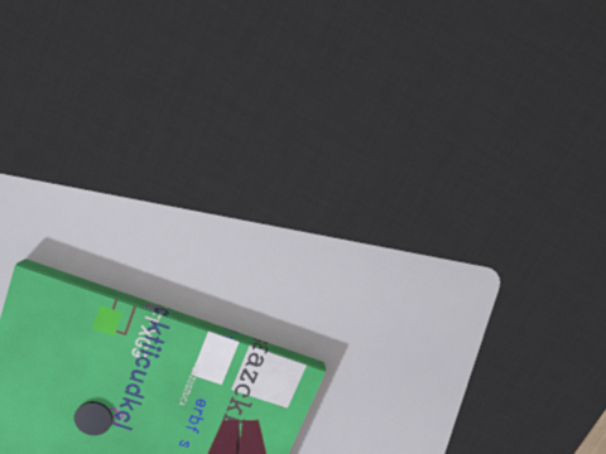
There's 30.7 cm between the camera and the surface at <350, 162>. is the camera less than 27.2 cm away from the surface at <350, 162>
Nope.
